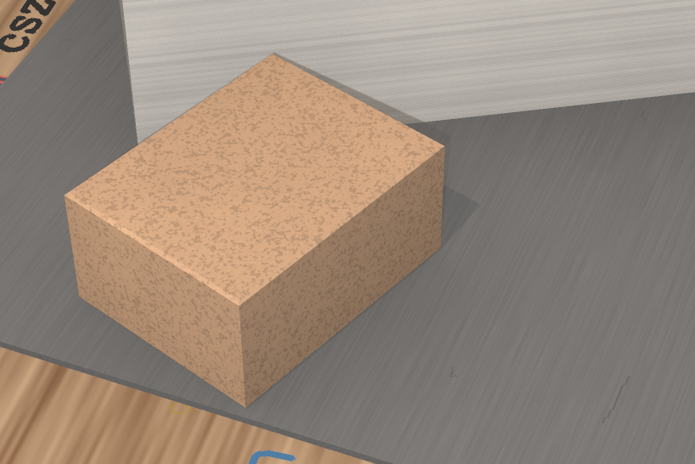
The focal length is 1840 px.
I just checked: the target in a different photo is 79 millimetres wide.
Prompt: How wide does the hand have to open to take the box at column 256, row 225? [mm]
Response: 81 millimetres.

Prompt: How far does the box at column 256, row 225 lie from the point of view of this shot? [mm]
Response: 418 millimetres.

